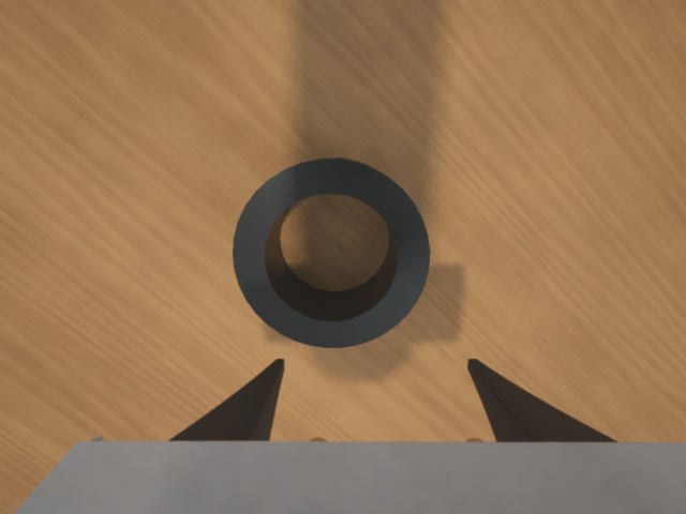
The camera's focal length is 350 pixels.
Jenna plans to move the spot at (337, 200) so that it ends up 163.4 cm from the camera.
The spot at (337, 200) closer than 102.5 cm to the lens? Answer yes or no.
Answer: yes
